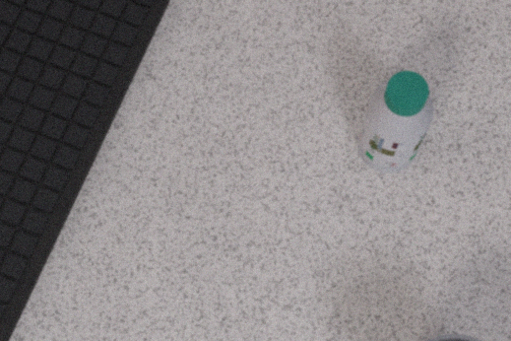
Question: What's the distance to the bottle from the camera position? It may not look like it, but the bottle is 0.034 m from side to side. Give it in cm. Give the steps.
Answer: Real span ≈ 3.4 cm (given)
Endpoints: (366, 112), (425, 131)
Span in pixels = sqrt((425 - 366)^2 + (131 - 112)^2) = 62 px
Focal length ≈ 1220 px
Depth = focal length * real span / span in pixels = 1220 * 3.4 / 62 = 66.9 cm
